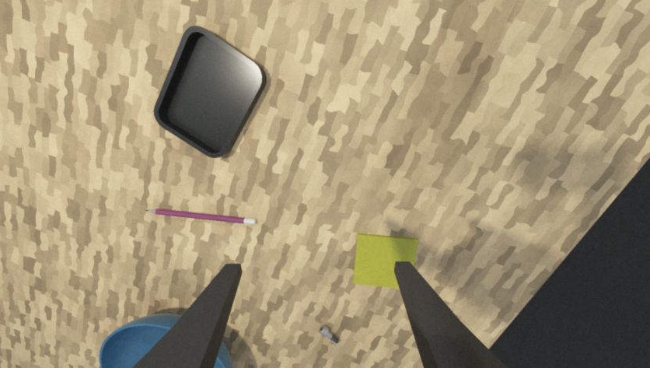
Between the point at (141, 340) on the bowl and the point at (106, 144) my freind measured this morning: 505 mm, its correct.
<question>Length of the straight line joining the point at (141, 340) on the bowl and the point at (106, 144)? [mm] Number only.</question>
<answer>505</answer>
